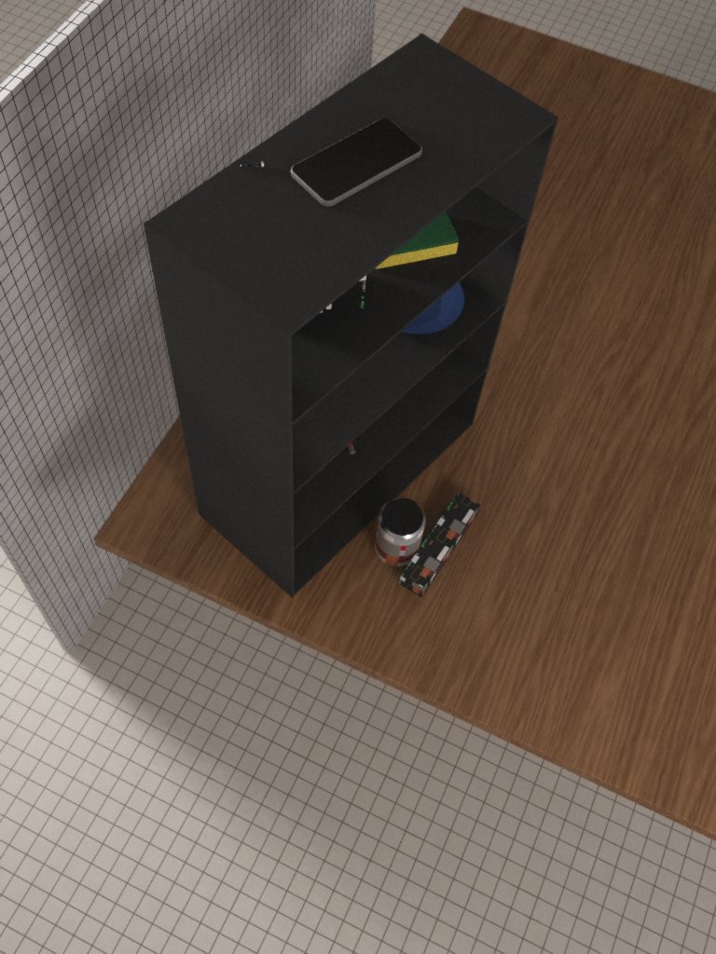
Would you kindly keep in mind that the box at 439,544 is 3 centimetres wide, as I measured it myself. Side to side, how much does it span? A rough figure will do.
3 centimetres
